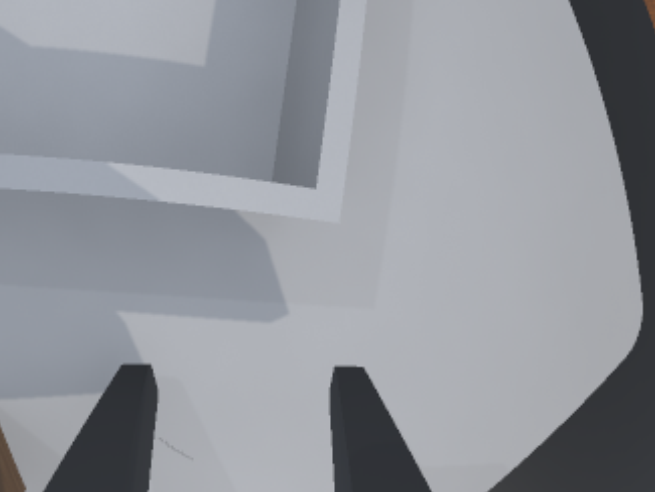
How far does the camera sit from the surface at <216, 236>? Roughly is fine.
about 11 centimetres
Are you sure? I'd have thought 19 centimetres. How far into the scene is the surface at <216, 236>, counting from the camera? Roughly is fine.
about 11 centimetres
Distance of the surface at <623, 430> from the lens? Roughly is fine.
about 21 centimetres
